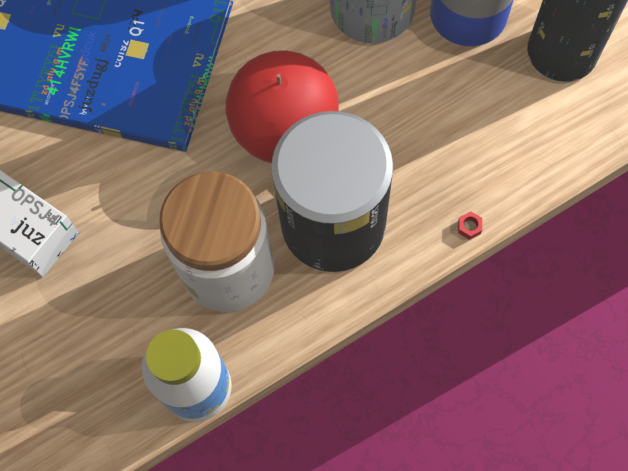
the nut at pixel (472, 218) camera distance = 692 mm
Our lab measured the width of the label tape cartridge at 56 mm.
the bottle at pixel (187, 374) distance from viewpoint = 562 mm
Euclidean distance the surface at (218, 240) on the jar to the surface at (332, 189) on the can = 75 mm
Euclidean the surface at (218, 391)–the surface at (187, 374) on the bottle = 58 mm
